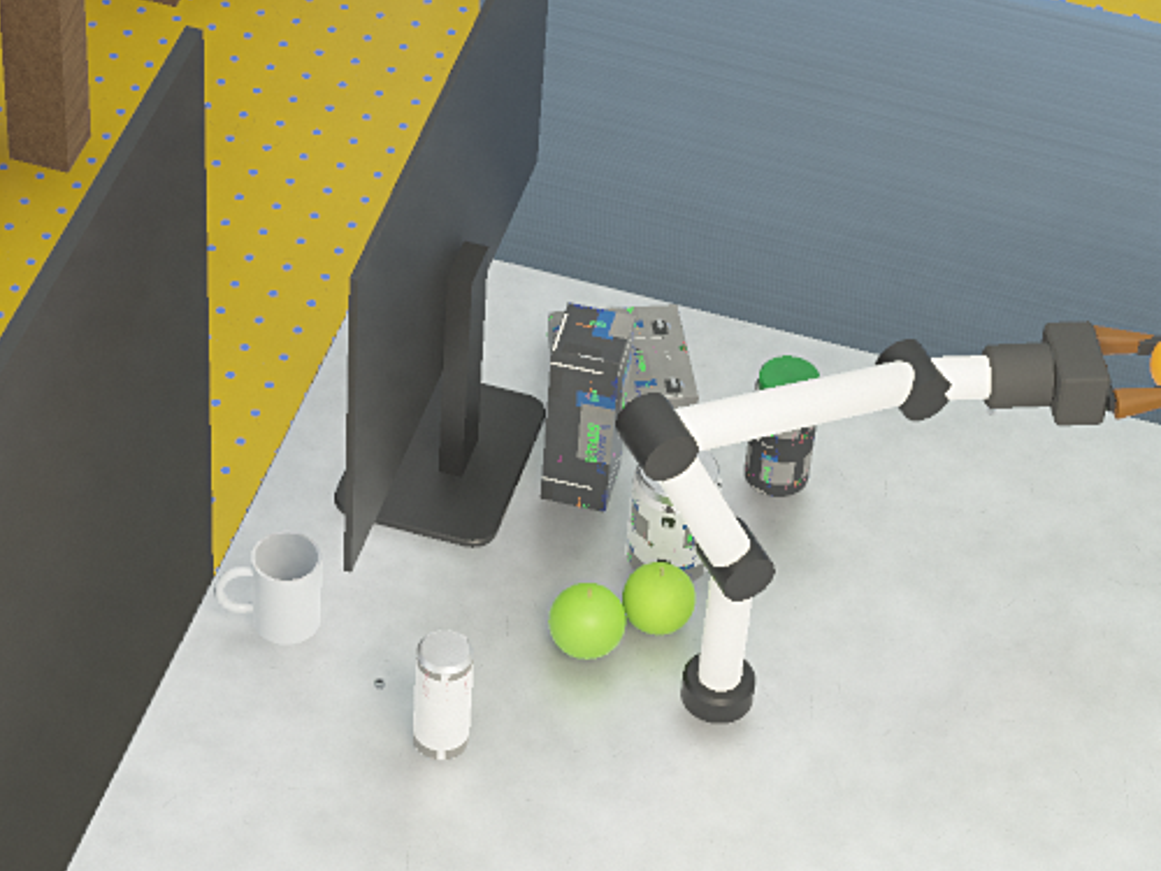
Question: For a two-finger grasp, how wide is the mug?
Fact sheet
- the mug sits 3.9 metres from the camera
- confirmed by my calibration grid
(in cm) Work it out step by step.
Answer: Depth = 390.0 cm, as given
Edges: (214, 588), (319, 588)
Size in pixels = 319 - 214 = 105 px
Focal length ≈ 3710 px
Real size = depth * size in pixels / focal length = 390.0 * 105 / 3710 = 11.0 cm
